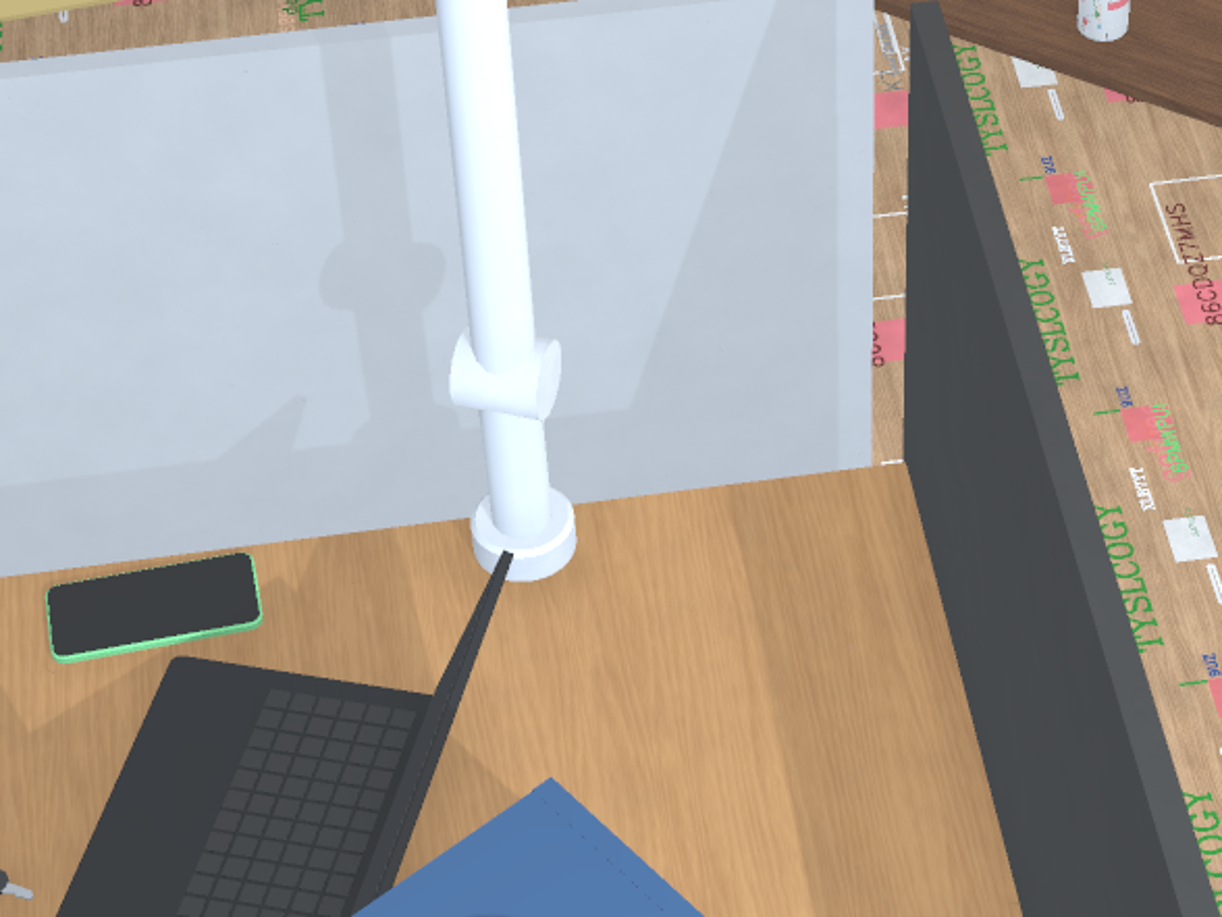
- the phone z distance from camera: 2.45 meters.
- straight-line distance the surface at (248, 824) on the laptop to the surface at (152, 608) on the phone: 0.23 meters.
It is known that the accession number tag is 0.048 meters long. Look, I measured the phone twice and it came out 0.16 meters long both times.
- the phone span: 0.16 meters.
